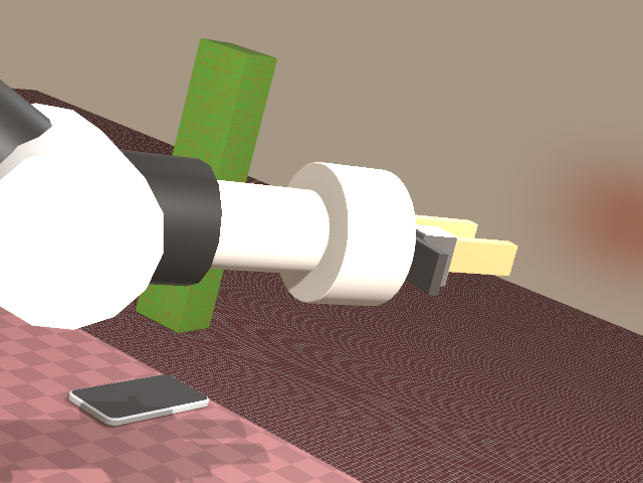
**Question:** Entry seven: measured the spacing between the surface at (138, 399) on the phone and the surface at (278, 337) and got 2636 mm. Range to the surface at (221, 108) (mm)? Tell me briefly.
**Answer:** 3405 mm.

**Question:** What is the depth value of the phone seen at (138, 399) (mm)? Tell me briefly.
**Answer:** Depth: 1137 mm.

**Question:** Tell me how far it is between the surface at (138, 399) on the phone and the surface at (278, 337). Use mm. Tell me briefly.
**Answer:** No need to estimate: it's 2636 mm.

